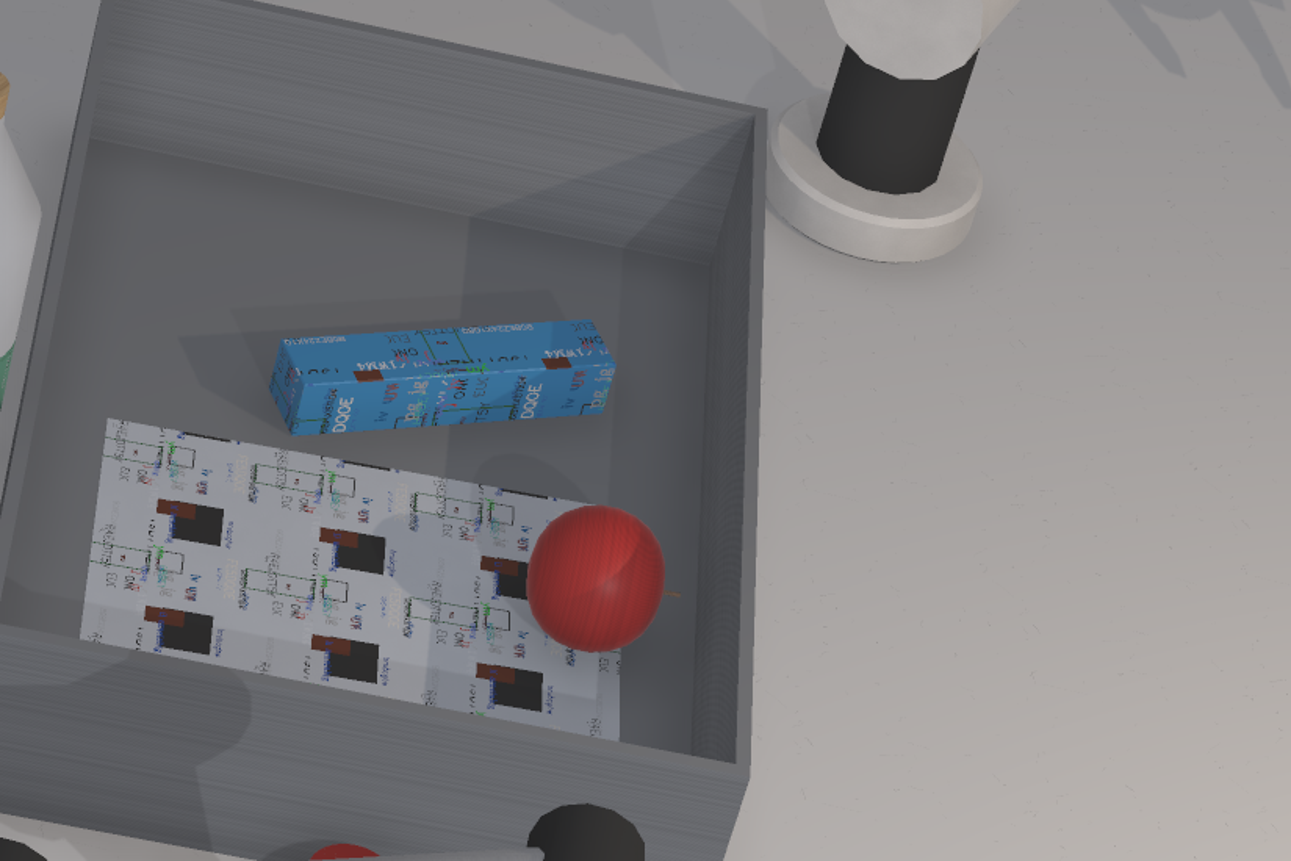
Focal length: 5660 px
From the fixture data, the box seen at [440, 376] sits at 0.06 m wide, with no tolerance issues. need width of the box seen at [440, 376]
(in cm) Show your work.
Physical size = 6.0 cm (your figure)
There's nothing to calculate: the width is 6.0 cm.
